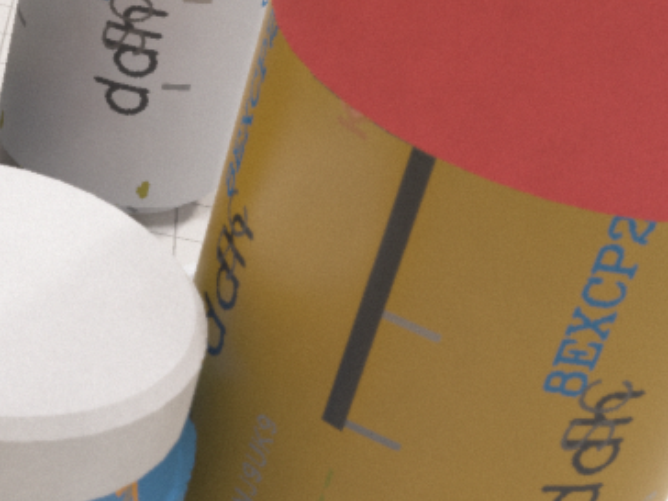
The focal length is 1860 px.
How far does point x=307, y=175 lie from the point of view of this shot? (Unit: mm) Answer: Close to 230mm.
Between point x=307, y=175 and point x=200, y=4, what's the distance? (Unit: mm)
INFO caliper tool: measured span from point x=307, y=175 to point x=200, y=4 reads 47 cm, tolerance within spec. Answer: 470mm
